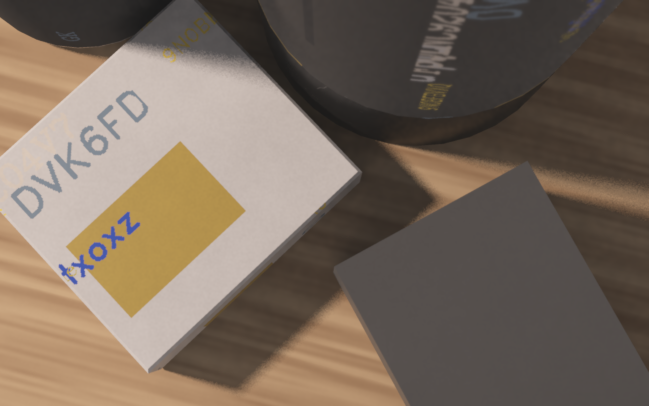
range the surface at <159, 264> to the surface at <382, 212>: 6.3 centimetres.
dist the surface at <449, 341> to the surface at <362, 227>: 5.2 centimetres.
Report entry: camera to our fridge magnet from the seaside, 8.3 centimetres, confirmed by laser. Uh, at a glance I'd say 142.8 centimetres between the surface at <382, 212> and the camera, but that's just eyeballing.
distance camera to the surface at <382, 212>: 28.1 centimetres.
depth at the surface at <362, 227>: 28 centimetres.
